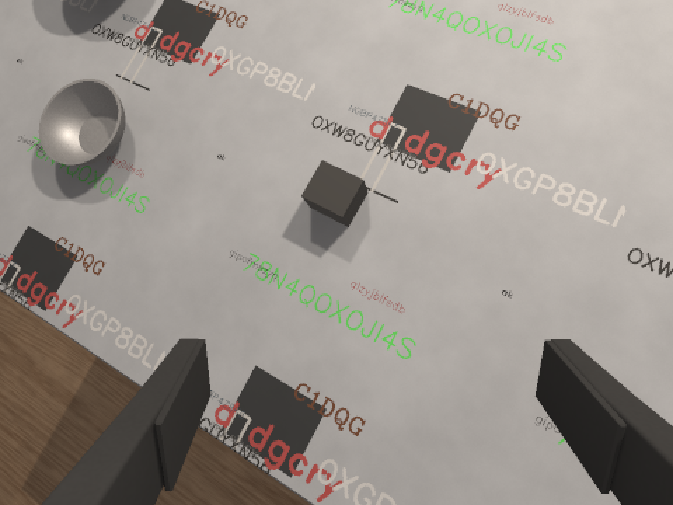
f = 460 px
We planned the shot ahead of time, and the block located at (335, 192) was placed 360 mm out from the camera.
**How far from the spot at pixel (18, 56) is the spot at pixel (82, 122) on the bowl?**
Straight line: 130 mm.

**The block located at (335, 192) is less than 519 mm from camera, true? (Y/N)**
Y.

